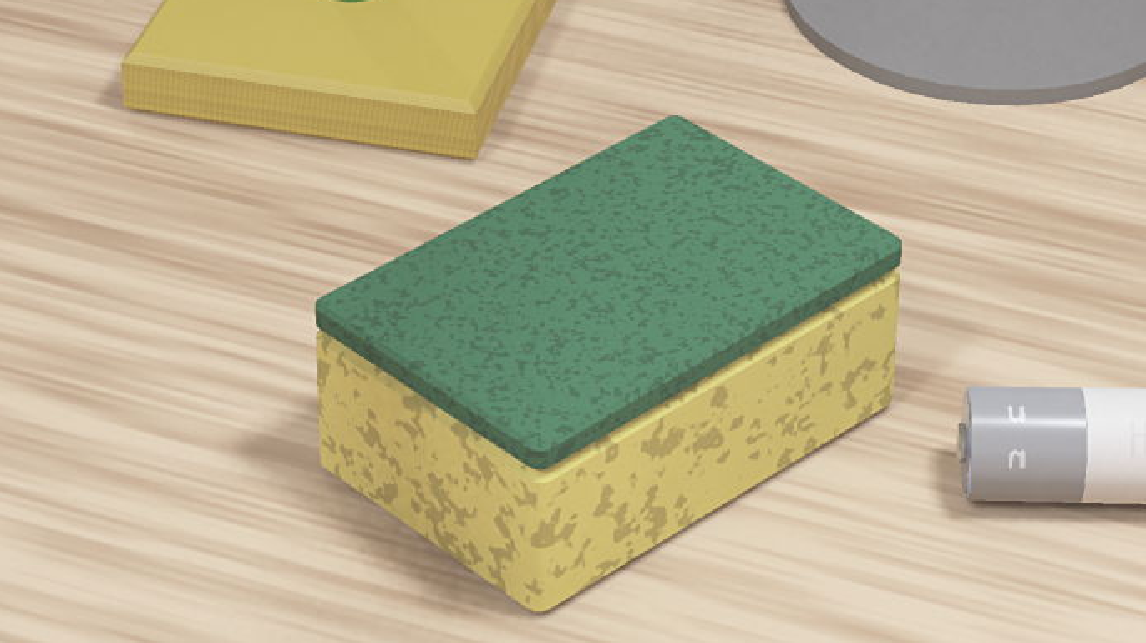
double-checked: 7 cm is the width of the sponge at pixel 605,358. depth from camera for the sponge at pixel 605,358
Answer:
68.2 cm
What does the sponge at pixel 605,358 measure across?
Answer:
7 cm
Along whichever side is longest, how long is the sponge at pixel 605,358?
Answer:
10.4 cm
